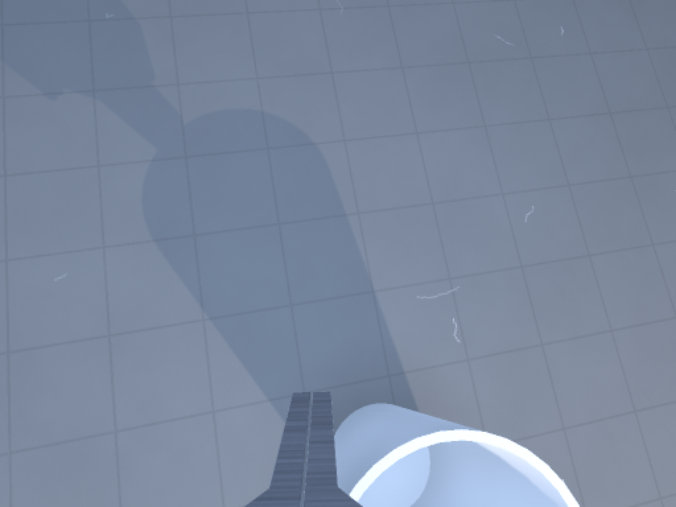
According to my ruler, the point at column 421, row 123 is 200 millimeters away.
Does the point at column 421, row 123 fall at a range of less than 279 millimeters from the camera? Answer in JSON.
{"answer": true}
